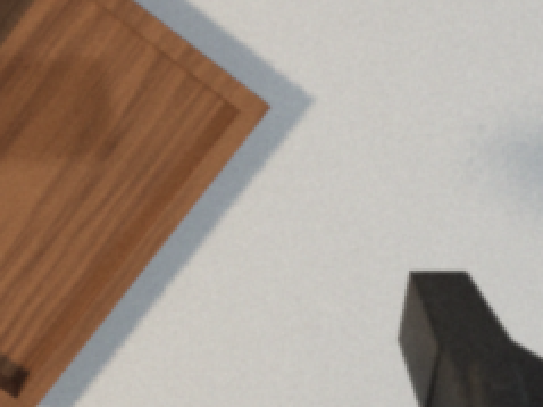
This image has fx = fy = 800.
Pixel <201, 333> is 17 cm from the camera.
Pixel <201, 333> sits 17 cm from the camera.
